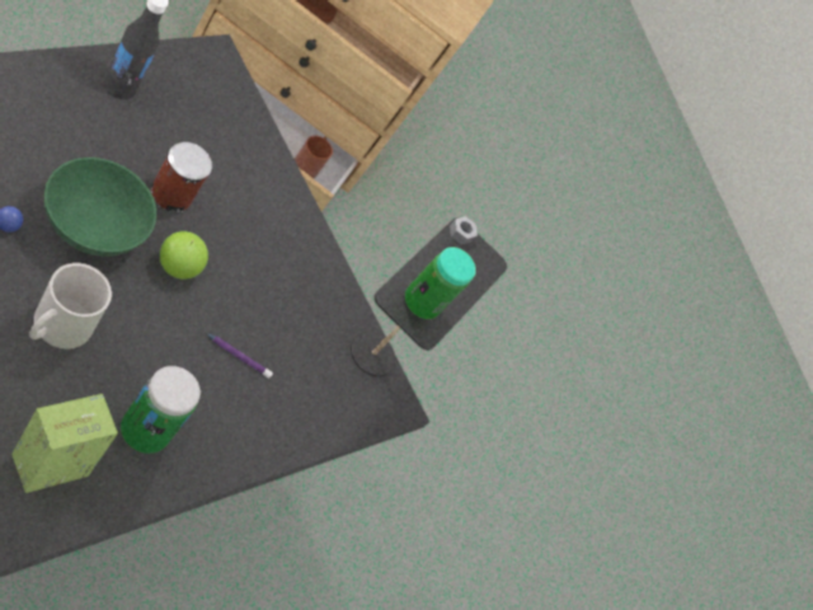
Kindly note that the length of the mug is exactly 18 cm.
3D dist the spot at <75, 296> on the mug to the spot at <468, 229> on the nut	88 cm.
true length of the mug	18 cm.
